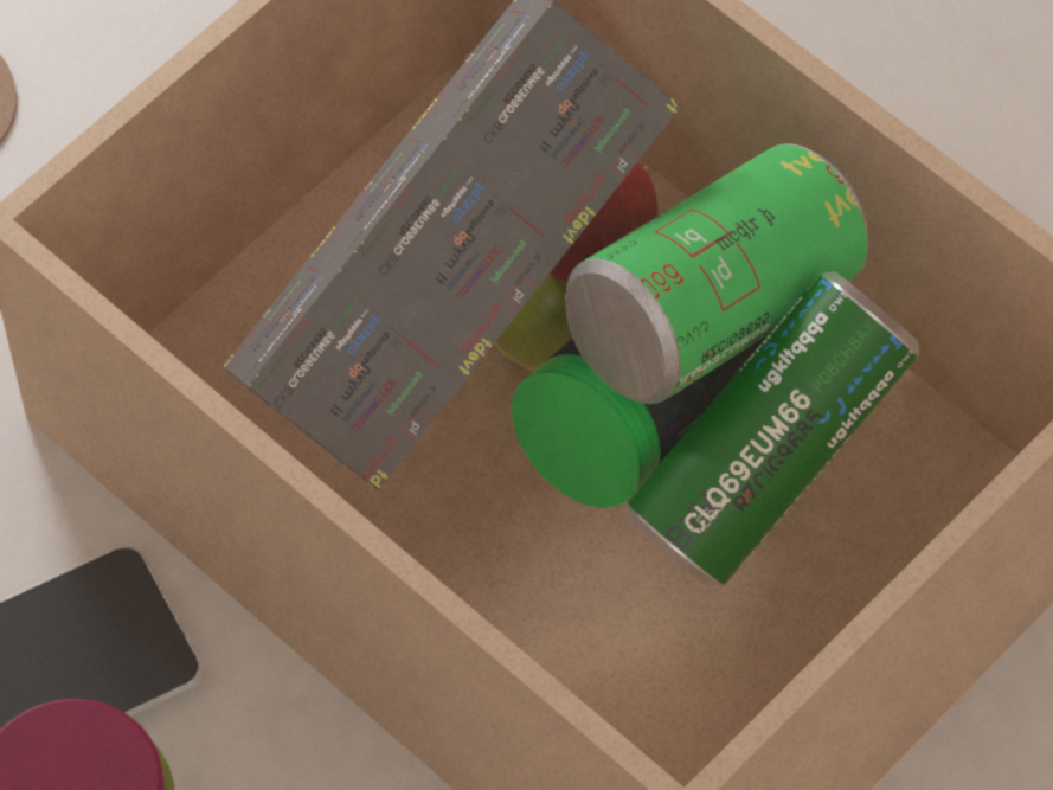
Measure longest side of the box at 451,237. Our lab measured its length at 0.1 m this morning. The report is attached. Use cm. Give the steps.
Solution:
Physical span ≈ 10.0 cm (from the question)
There's nothing to calculate: the length is 10.0 cm.
